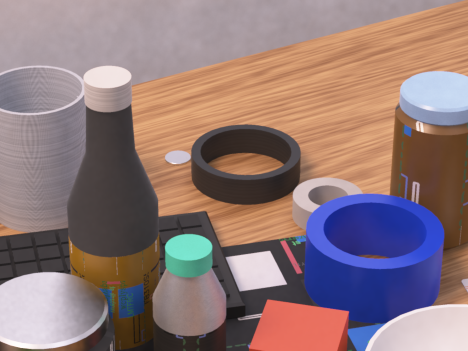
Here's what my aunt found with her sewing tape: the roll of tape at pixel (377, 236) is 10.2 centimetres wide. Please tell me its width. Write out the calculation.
True span = 10.2 cm (as stated)
No estimate is needed, so the answer is 10.2 cm.
